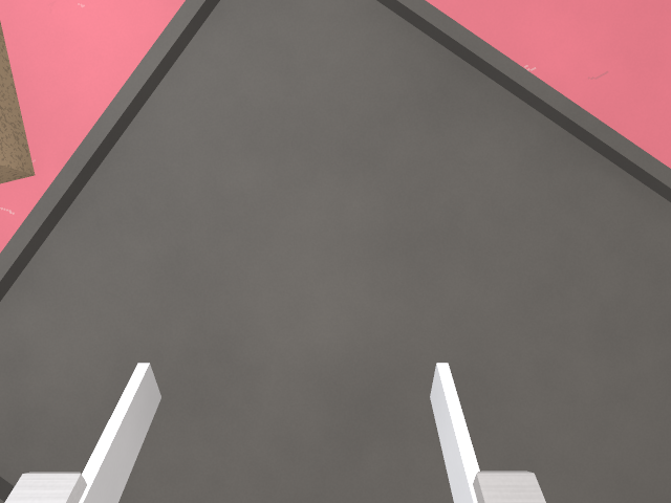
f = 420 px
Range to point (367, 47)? The camera is 16.2 centimetres from point (367, 47).
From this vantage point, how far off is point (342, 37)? Point (342, 37) sits about 16.3 centimetres away.
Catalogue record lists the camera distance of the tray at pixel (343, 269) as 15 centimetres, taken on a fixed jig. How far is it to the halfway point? That comes to 7.5 centimetres.
